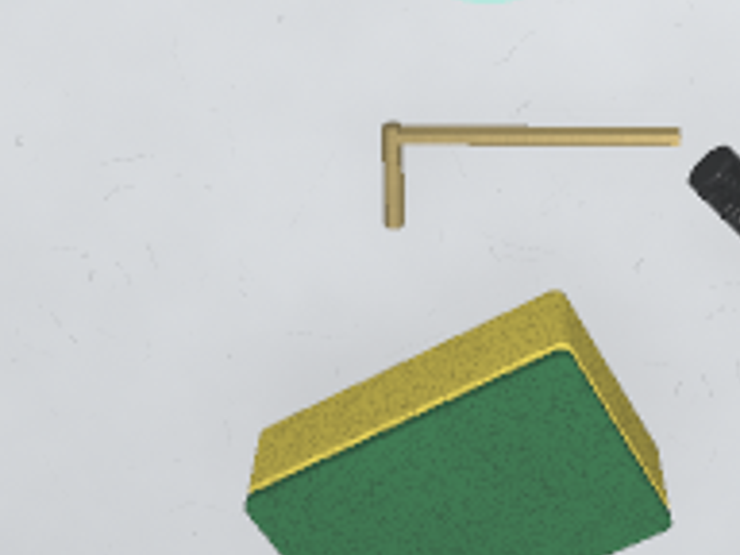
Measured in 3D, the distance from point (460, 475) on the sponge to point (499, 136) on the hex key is 10 cm.
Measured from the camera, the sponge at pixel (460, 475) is 43 cm away.
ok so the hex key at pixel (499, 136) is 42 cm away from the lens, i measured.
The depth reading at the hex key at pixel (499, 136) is 42 cm.
